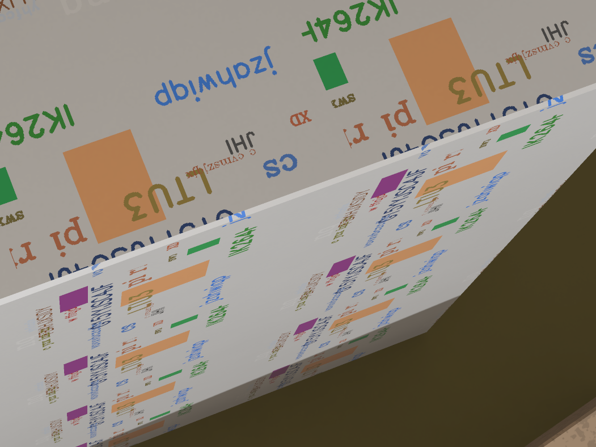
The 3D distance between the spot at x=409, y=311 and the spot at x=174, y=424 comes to 0.079 metres.
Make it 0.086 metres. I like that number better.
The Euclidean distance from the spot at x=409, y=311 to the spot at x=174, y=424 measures 0.079 metres.
